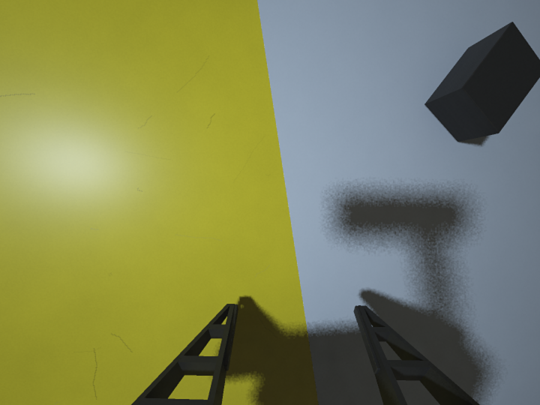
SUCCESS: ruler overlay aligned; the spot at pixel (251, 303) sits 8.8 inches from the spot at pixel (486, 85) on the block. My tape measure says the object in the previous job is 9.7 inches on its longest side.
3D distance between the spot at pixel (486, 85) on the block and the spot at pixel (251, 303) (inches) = 8.8
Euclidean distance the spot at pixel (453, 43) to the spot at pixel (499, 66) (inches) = 1.7
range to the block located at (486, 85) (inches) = 5.7
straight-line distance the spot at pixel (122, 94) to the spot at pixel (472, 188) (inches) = 10.9
